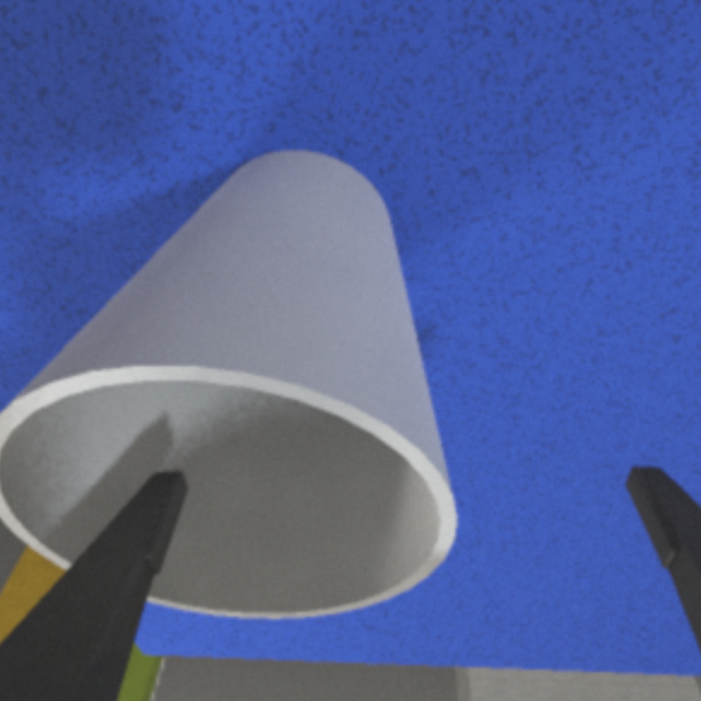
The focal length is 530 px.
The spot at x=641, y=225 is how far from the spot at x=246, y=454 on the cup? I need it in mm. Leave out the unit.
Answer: 147
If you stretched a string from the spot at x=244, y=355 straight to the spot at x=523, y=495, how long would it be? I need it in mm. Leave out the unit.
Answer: 245
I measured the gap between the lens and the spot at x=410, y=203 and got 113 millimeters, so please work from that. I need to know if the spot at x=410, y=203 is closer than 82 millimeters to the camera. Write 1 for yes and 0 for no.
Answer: 0
